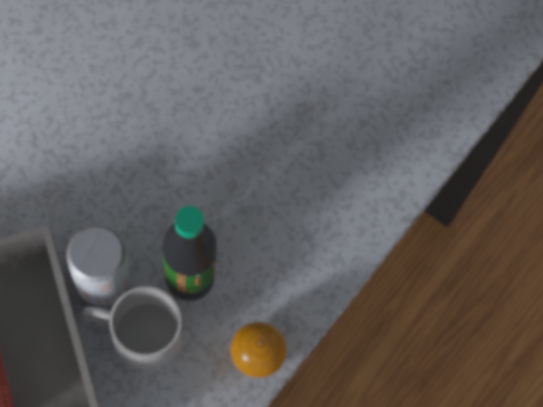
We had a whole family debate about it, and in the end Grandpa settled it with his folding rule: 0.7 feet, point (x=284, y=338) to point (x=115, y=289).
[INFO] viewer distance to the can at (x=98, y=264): 4.8 feet.
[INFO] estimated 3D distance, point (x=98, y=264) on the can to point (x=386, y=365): 3.9 feet.
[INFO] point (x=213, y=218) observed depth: 5.3 feet.
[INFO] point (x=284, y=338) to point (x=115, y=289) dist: 0.7 feet.
